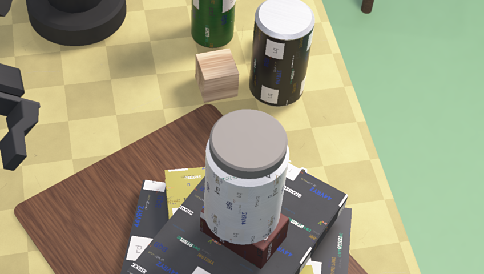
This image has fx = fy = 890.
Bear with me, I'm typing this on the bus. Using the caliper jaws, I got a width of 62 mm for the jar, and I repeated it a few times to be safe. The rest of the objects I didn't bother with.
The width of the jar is 62 mm.
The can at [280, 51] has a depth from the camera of 861 mm.
